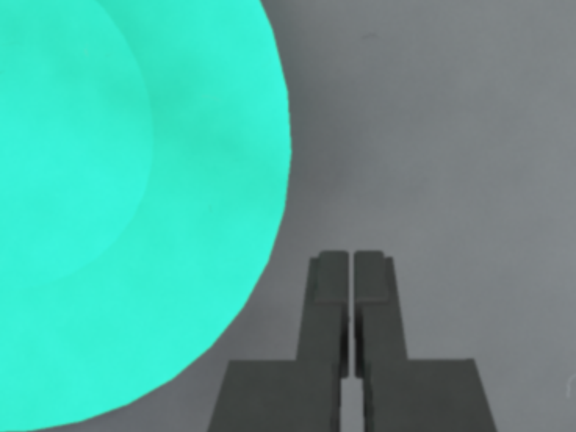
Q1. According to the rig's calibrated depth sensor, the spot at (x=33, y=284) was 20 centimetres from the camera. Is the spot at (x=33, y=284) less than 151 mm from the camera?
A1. Nope.

